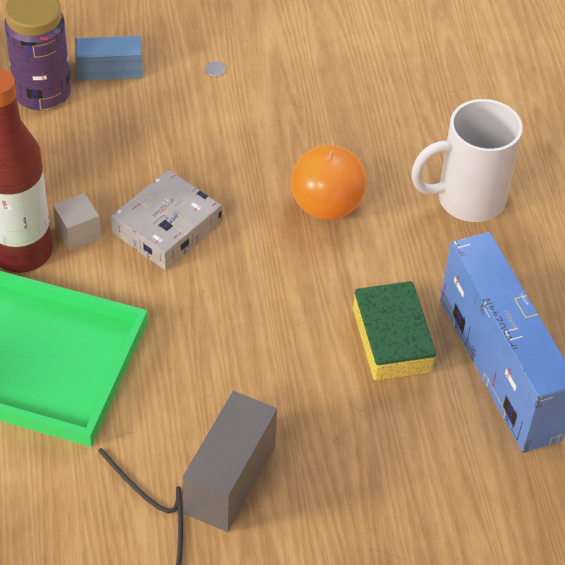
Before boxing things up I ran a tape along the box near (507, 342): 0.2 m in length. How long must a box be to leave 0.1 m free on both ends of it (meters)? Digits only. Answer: 0.4
